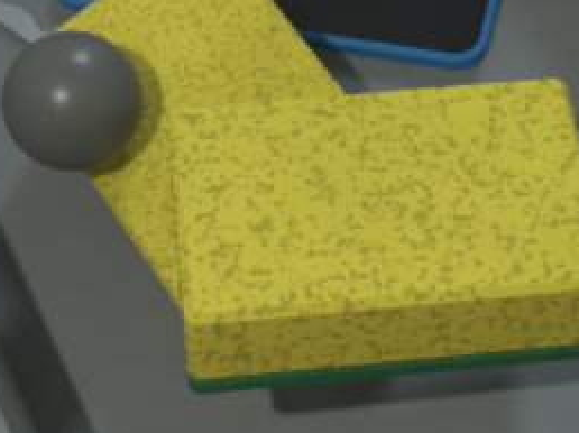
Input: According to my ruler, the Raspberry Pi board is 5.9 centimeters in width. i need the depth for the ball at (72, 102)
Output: 52.6 centimeters.
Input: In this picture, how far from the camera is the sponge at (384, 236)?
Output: 48 centimeters.
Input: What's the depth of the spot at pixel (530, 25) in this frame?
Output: 60.6 centimeters.
